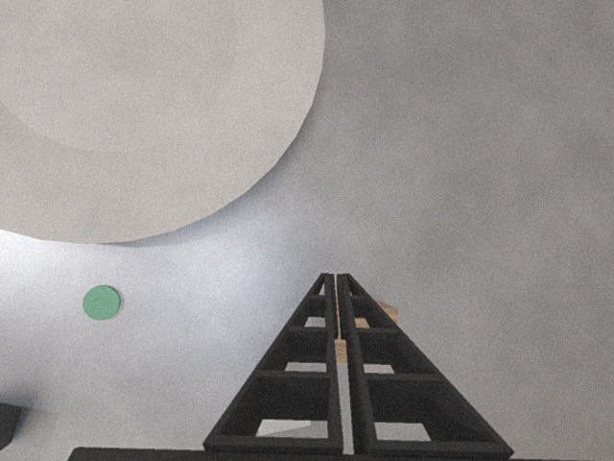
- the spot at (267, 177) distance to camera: 20.3 centimetres
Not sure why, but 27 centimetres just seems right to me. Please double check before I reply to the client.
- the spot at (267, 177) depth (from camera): 20.3 centimetres
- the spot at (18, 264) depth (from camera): 18.3 centimetres
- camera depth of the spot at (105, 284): 18.8 centimetres
